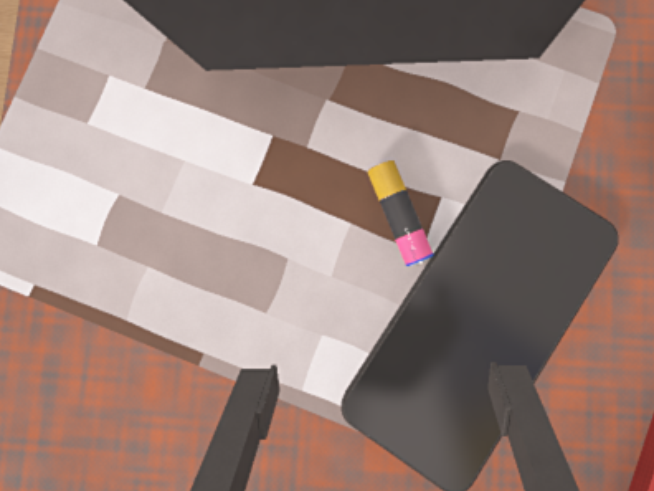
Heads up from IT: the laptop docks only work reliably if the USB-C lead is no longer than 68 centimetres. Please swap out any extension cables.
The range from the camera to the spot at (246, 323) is 21.9 centimetres.
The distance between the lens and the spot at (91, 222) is 23.3 centimetres.
